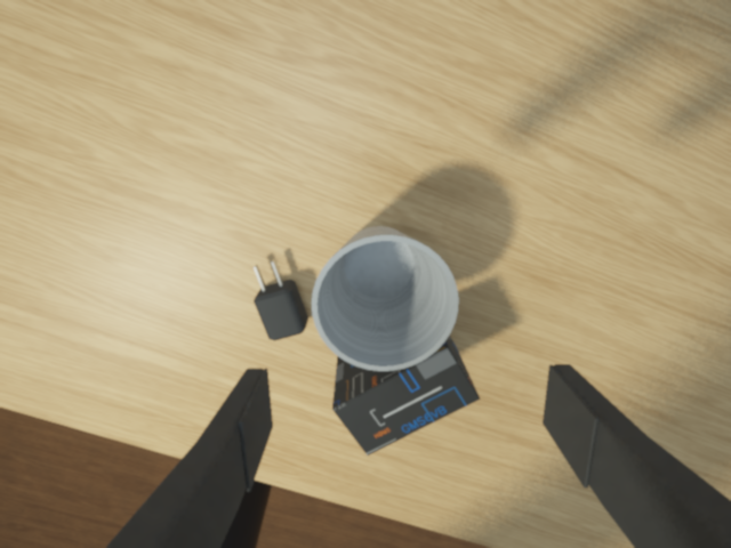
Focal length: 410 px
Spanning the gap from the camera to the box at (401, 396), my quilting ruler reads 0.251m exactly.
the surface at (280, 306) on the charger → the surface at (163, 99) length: 0.15m
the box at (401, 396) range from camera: 0.251m
